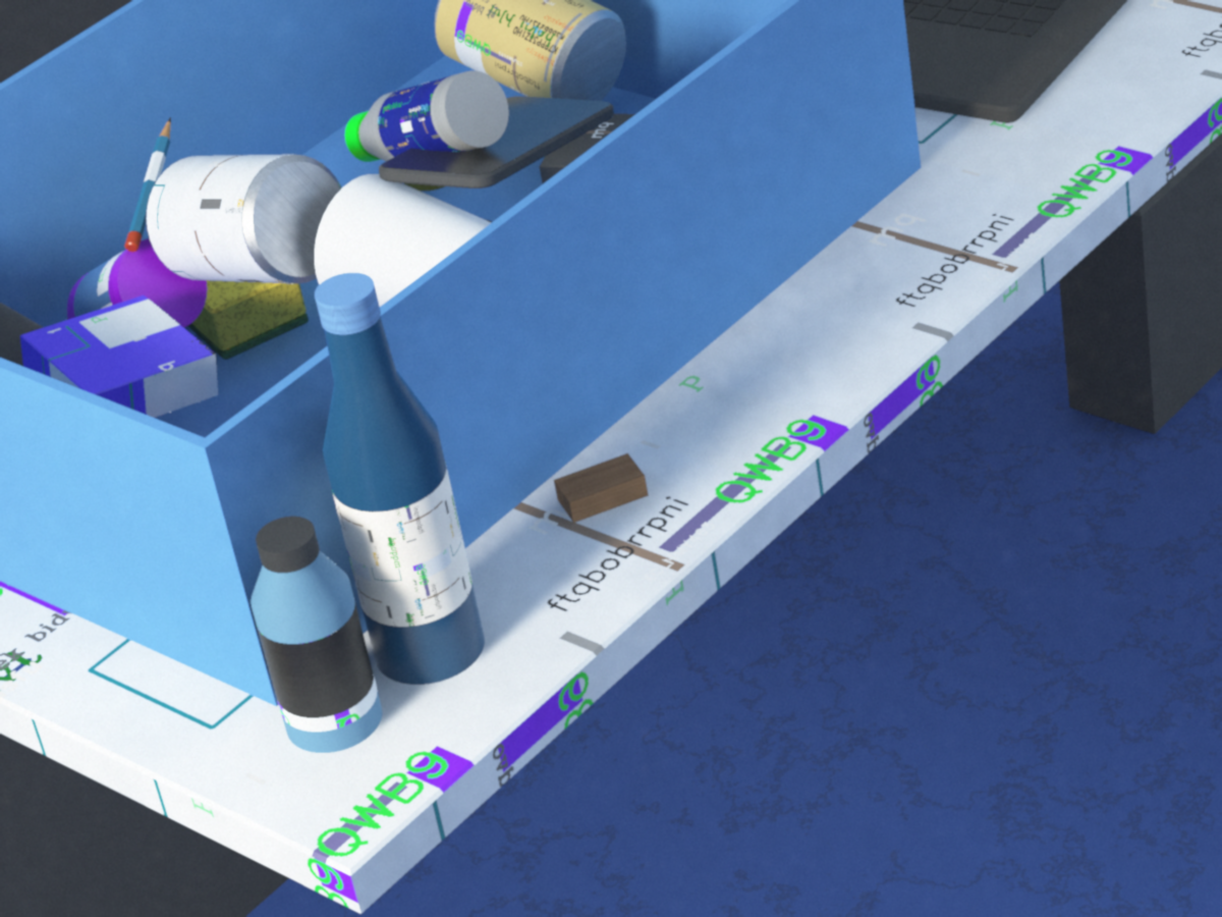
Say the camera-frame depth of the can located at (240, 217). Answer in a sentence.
The can located at (240, 217) sits 5.9 feet from the camera.
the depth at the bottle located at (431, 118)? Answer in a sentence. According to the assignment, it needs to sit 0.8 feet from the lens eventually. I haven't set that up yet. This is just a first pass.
The bottle located at (431, 118) sits 6 feet from the camera.
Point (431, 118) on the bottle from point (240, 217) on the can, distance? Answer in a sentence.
The straight-line distance between point (431, 118) on the bottle and point (240, 217) on the can is 0.4 feet.
